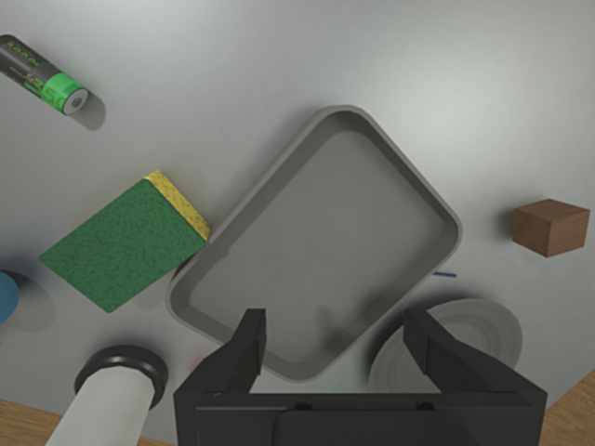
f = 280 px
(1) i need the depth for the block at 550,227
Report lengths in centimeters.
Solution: 28.6 cm
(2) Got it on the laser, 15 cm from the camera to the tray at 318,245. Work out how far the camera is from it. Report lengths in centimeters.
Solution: 15 cm
